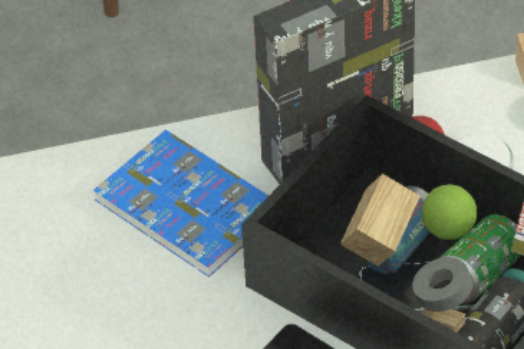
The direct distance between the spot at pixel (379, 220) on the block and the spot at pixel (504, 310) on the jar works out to 0.18 meters.
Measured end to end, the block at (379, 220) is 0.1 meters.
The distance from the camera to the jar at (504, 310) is 2.7 meters.
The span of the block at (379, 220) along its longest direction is 0.1 meters.
